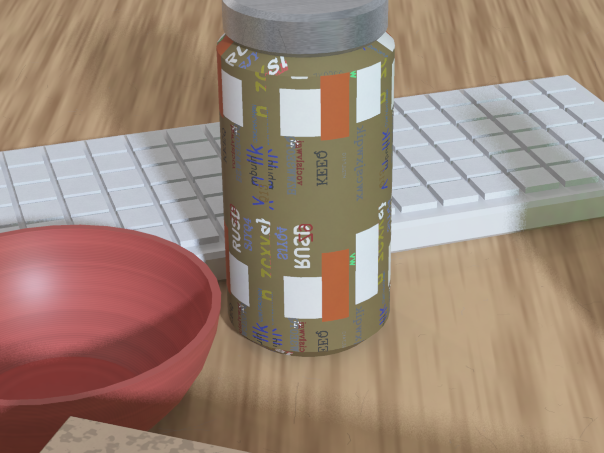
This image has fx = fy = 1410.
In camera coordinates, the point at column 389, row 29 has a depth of 83.3 cm.
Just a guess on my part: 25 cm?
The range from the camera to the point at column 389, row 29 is 83.3 cm.
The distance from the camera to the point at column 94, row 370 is 50.8 cm.
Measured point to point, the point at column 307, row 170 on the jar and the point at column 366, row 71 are 3.9 cm apart.
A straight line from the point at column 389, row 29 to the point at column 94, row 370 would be 38.8 cm long.
